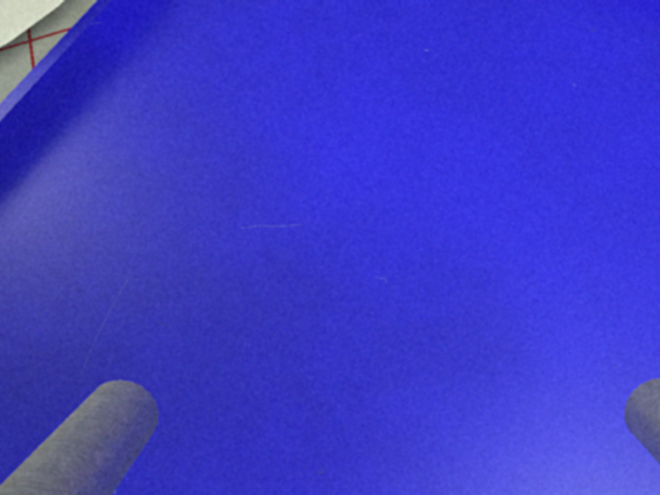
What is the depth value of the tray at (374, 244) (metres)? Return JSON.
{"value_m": 0.182}
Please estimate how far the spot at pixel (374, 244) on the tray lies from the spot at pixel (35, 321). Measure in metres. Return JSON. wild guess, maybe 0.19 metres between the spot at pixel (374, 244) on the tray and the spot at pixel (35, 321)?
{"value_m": 0.115}
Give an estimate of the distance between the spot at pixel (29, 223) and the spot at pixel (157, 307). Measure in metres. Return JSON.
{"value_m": 0.059}
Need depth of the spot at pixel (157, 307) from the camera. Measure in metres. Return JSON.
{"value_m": 0.184}
